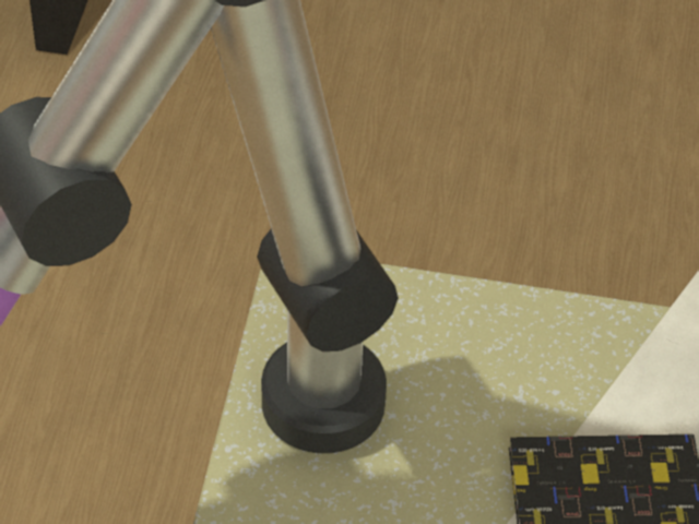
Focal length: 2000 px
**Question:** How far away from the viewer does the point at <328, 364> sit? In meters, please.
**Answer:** About 1.49 meters.

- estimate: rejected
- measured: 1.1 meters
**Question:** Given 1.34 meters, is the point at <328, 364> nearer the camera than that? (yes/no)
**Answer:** Yes.

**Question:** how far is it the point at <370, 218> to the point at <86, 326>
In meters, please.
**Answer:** About 0.29 meters.

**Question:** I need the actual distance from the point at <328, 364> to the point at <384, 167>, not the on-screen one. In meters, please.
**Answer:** About 0.86 meters.

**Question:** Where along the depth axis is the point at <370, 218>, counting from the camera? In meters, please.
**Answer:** About 1.9 meters.

